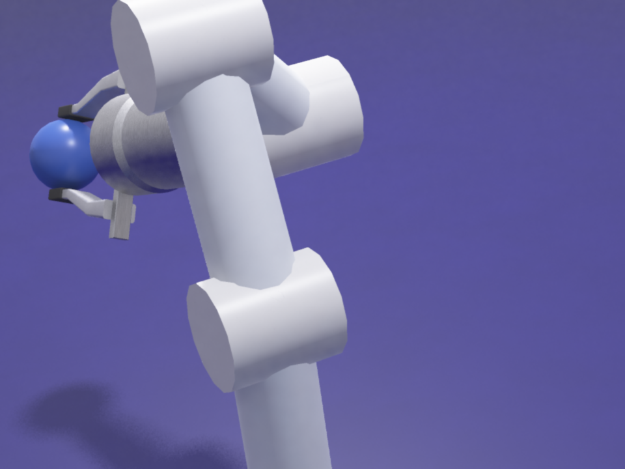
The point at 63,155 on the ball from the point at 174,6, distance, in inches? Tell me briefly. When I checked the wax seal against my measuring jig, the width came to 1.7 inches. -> About 13 inches.
